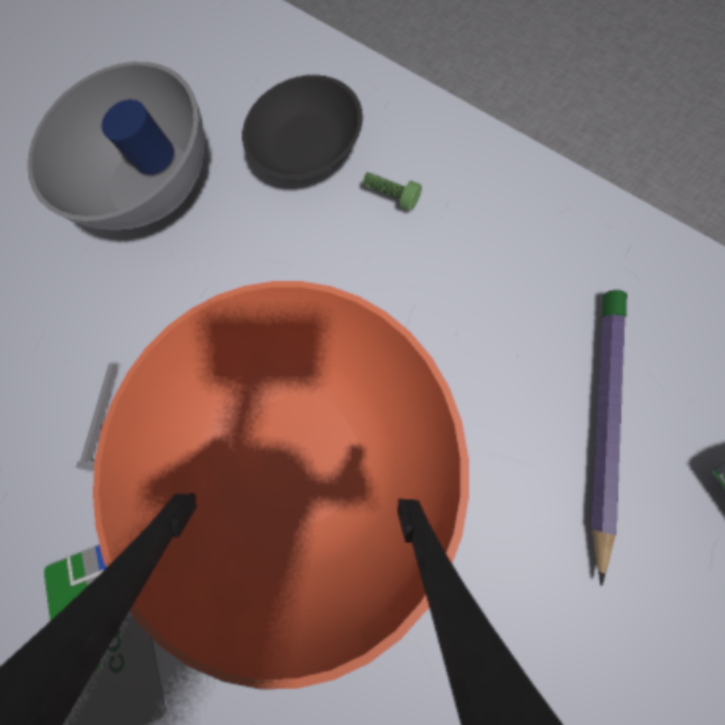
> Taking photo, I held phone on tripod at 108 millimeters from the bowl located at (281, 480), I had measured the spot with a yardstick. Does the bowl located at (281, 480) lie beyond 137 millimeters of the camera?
No
